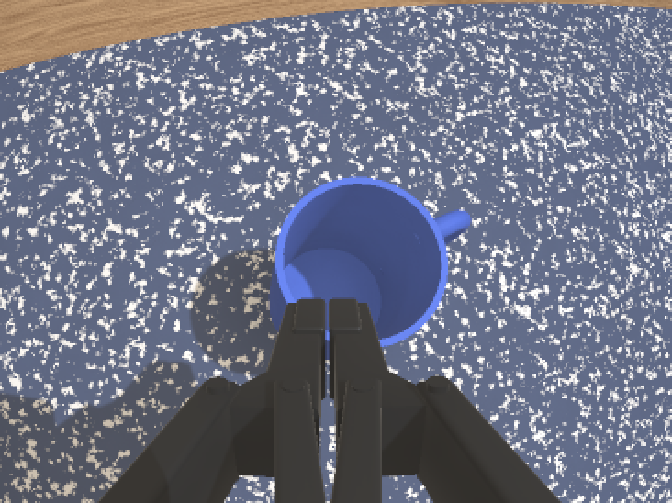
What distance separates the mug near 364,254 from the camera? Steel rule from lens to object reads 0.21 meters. 0.21 meters from the camera.
